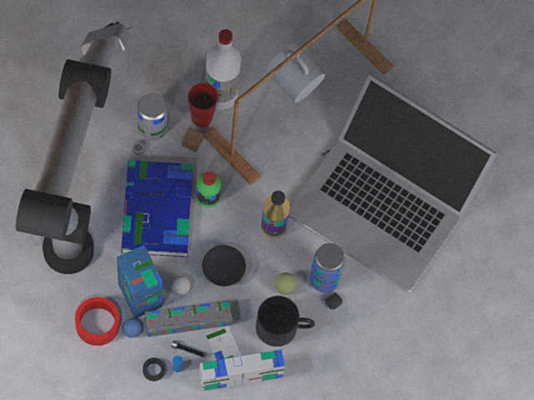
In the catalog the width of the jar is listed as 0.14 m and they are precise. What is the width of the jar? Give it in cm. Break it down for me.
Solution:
Real size ≈ 14.0 cm (from the question)
Answer: 14.0 cm
